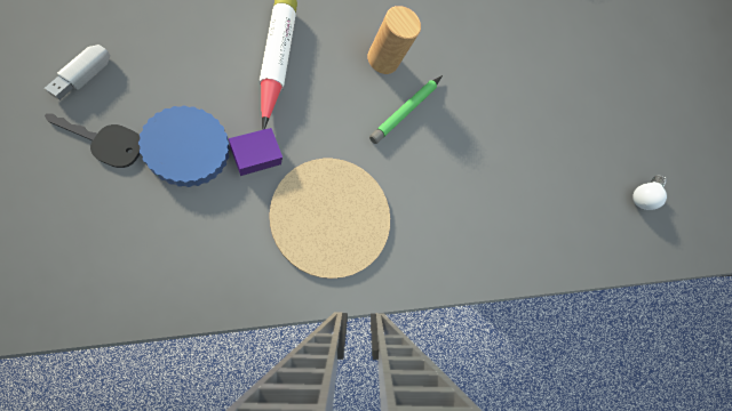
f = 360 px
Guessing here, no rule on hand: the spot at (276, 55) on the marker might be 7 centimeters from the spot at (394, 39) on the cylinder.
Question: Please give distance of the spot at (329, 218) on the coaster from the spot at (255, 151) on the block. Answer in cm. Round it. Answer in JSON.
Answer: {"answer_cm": 7}

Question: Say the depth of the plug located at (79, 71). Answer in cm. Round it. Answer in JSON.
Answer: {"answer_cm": 24}

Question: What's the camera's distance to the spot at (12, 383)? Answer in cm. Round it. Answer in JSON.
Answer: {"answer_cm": 89}

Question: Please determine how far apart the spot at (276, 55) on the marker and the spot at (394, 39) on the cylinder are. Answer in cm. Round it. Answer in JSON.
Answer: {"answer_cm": 9}

